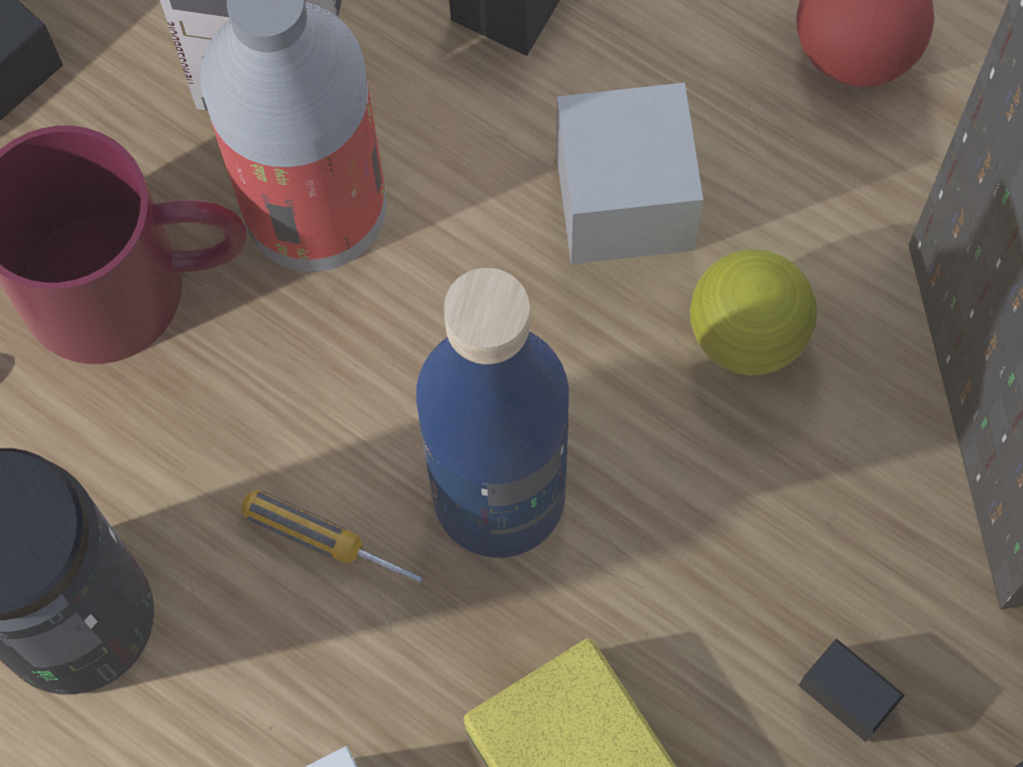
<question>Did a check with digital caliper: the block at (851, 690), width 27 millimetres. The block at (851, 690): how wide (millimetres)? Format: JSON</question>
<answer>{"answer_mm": 27}</answer>
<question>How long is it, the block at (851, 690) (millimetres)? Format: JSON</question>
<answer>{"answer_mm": 38}</answer>
